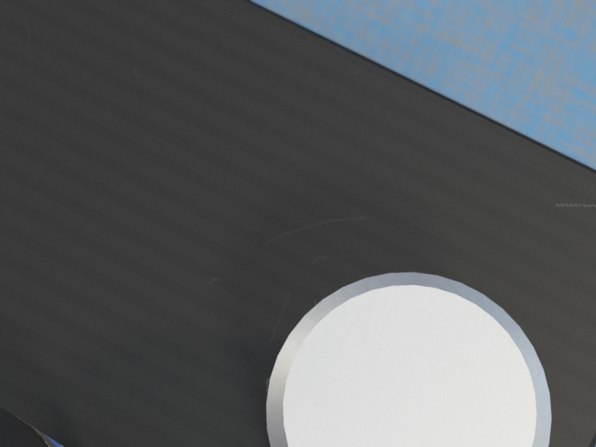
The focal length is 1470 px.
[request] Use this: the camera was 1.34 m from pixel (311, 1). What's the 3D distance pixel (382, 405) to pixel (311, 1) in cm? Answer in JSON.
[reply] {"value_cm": 100.9}
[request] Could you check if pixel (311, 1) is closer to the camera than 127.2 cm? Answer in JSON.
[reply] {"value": false}
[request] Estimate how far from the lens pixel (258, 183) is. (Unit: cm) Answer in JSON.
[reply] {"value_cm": 51.4}
